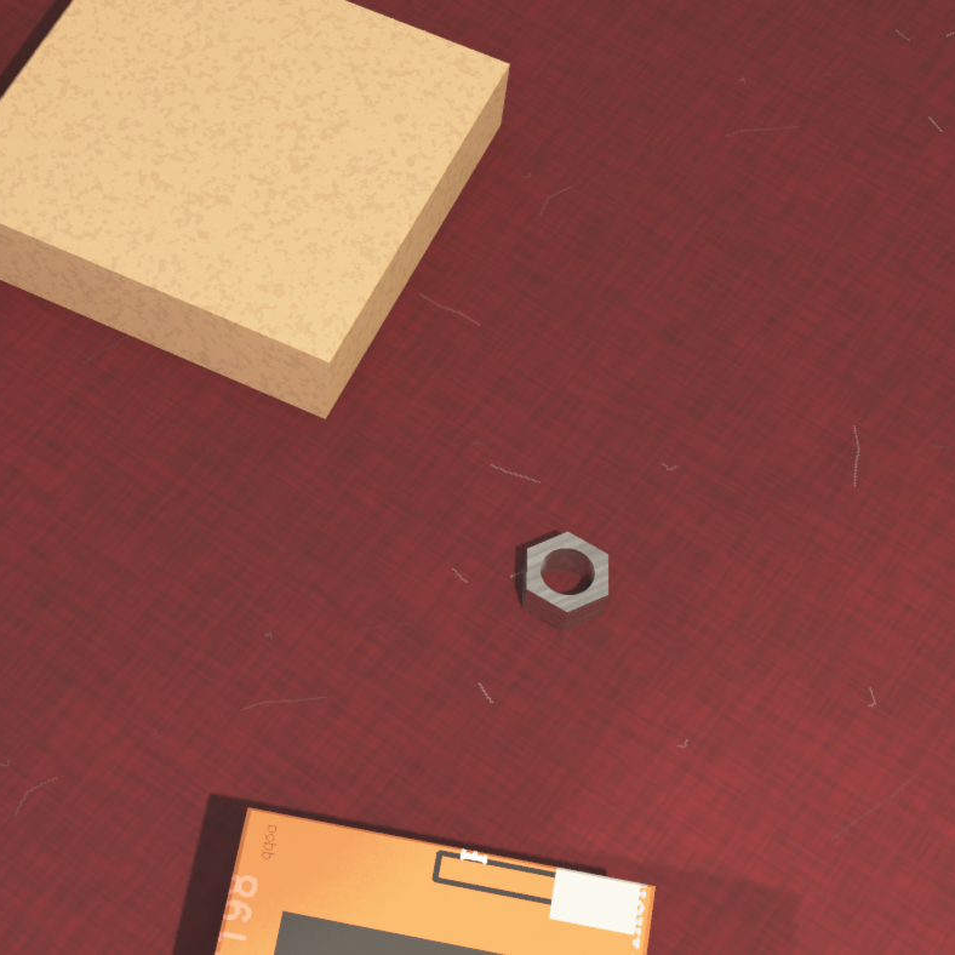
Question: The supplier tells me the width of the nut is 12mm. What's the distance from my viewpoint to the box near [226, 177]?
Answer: It's 401mm away.

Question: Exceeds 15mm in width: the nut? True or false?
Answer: False

